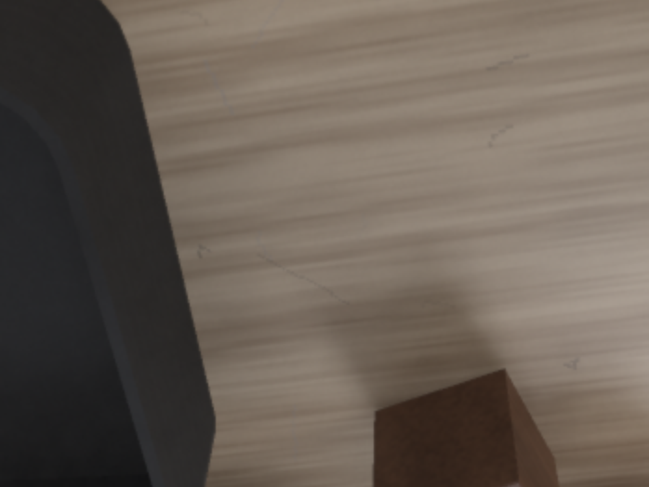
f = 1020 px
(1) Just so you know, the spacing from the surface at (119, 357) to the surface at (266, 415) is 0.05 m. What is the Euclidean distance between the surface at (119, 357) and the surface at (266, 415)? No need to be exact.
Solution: 0.05 m.
